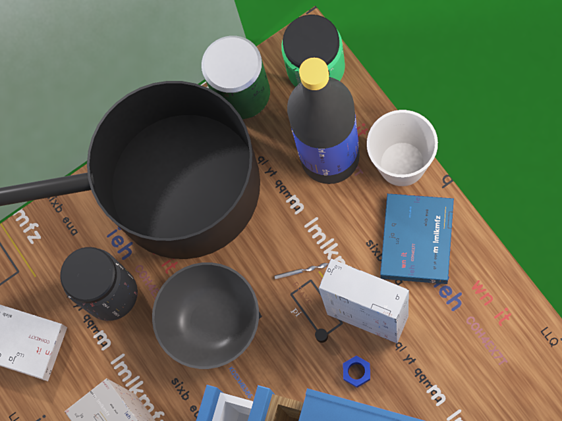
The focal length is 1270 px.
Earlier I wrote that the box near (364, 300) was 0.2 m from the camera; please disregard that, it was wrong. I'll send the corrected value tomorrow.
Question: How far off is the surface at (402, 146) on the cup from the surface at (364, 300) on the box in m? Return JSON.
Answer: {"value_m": 0.29}

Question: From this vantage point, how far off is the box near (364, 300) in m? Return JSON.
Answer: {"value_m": 1.39}

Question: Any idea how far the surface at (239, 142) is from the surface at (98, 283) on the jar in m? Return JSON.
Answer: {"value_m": 0.28}

